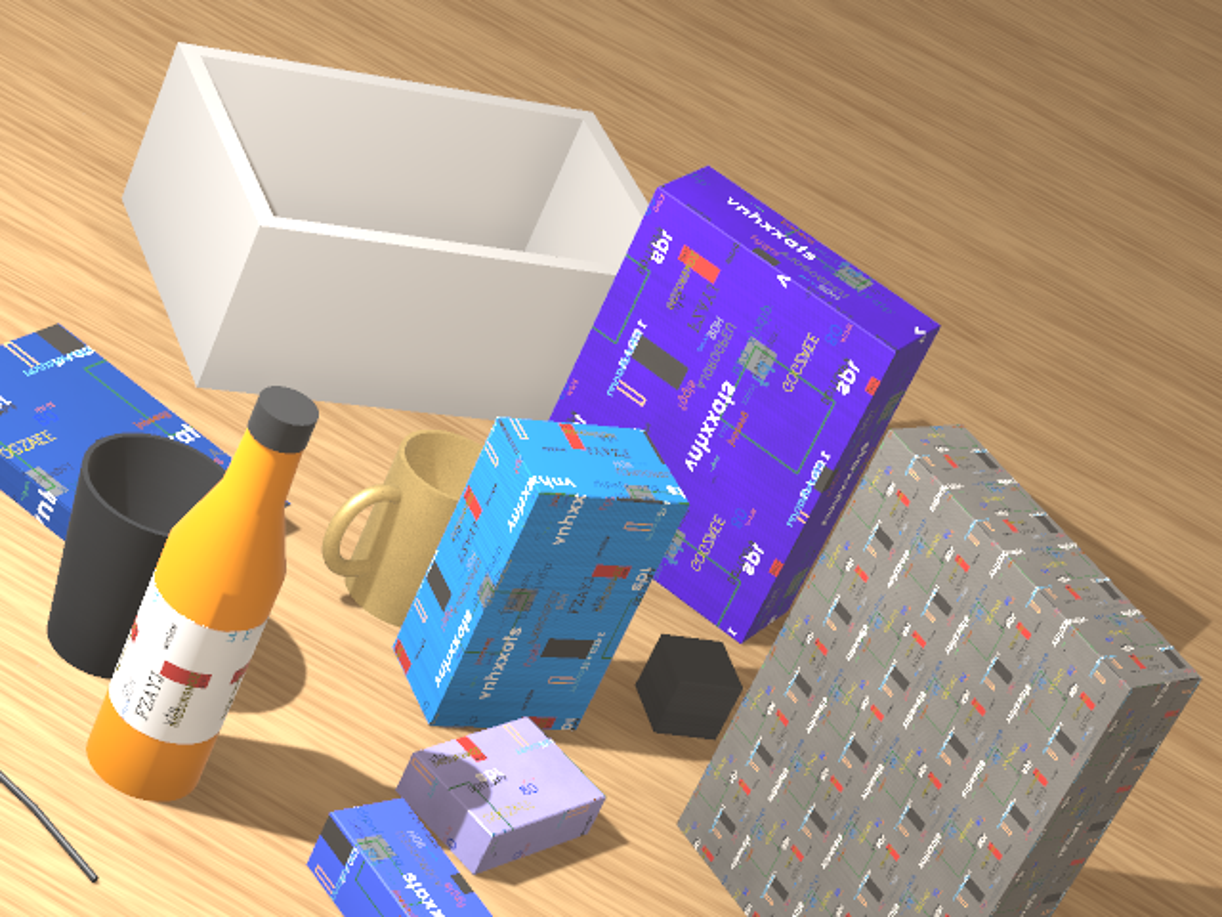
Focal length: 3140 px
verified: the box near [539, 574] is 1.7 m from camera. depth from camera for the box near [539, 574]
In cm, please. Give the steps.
Distance from the camera: about 170.0 cm (from the question)
There's nothing to calculate: the depth is 170.0 cm.
